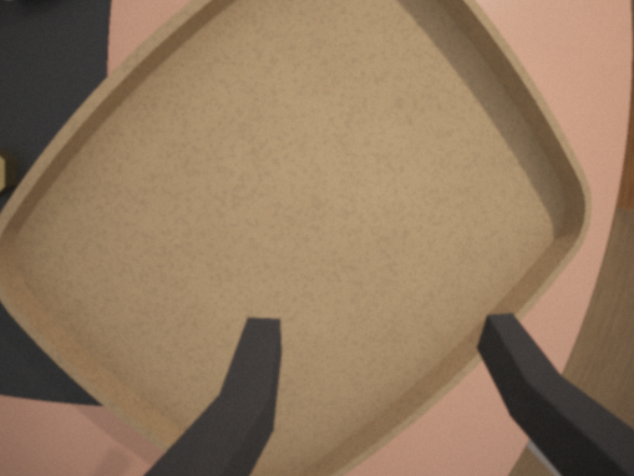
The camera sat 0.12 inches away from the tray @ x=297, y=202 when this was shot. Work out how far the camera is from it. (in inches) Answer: About 7.7 inches, going by the photo. Is 0.12 inches a typo?
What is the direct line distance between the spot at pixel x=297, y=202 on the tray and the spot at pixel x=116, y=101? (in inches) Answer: approximately 4.3 inches
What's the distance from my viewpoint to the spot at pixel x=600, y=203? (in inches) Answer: approximately 9.3 inches
